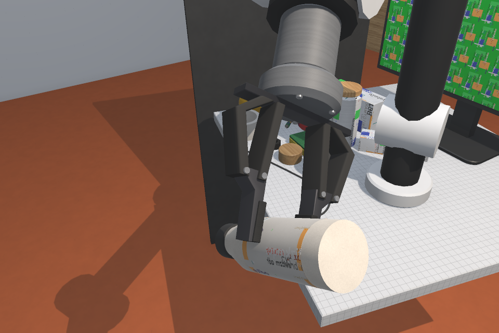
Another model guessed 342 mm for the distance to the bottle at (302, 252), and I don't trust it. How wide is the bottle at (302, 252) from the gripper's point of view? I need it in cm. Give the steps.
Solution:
Distance from the camera ≈ 25.2 cm
Edge pixels: (285, 279), (299, 218)
Apparent size = √((299 − 285)² + (279 − 218)²) = 63 px
Focal length ≈ 380 px
True size = distance from the camera × apparent size ÷ focal length = 25.2 × 63 ÷ 380 = 4.2 cm
